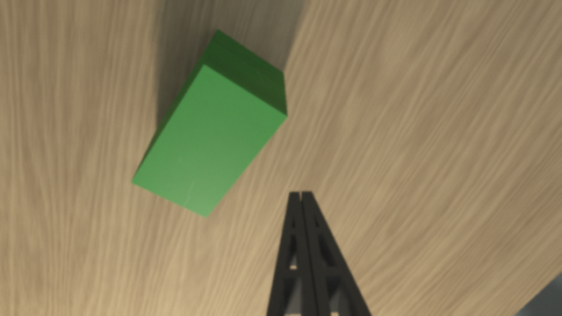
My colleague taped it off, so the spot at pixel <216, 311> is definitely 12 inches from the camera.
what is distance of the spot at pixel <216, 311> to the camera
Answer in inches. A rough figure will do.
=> 12
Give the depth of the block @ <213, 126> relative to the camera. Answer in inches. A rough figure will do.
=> 6
